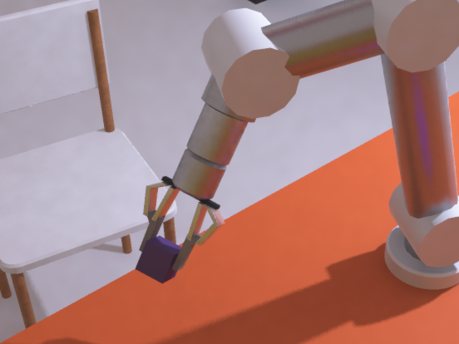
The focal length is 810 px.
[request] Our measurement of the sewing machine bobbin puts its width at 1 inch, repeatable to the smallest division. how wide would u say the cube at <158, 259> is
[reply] Around 1.9 inches across.
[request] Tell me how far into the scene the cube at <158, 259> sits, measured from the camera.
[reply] Roughly 44.6 inches.
